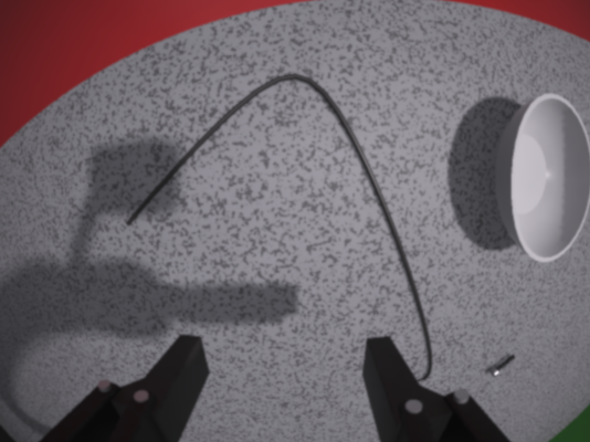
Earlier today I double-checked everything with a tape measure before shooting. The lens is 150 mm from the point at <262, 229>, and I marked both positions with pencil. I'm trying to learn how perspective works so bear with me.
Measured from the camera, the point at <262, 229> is 150 mm away.
